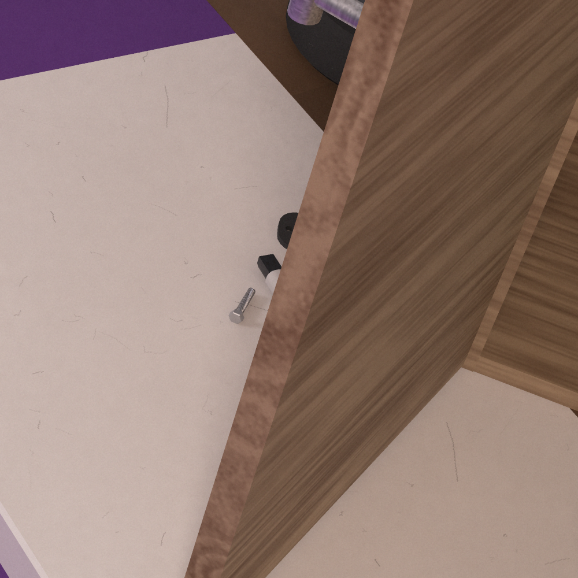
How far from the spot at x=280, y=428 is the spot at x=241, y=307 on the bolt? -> 9 inches
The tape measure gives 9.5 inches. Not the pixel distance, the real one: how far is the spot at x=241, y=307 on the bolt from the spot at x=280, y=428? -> 9.5 inches
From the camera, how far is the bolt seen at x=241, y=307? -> 35.9 inches
